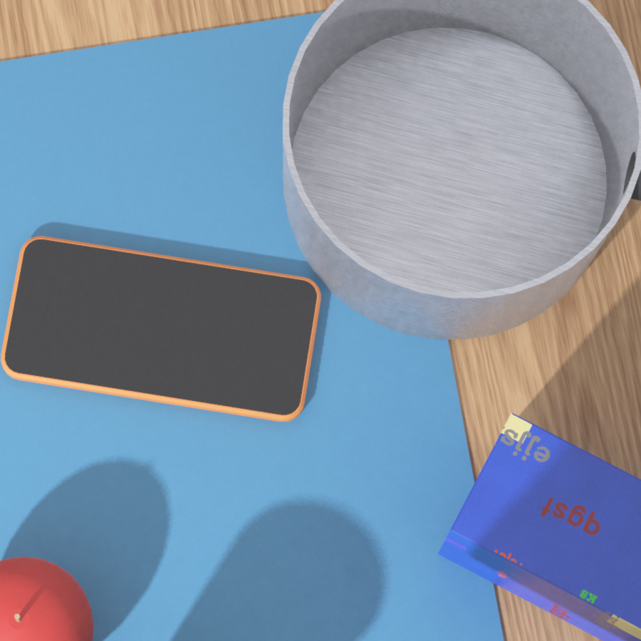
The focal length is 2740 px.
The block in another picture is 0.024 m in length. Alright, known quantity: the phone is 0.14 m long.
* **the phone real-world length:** 0.14 m.
